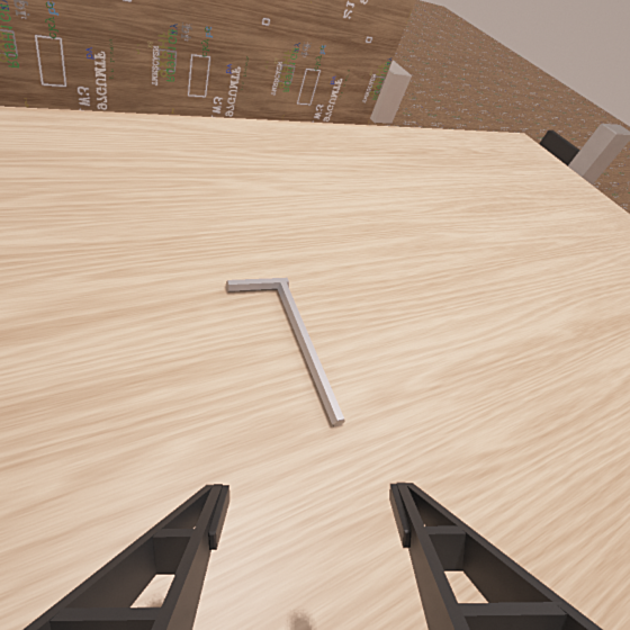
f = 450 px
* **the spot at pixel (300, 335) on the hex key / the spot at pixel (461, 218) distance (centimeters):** 20.5
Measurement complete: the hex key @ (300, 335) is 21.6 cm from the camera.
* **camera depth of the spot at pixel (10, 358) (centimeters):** 17.2
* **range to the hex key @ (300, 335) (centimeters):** 21.6
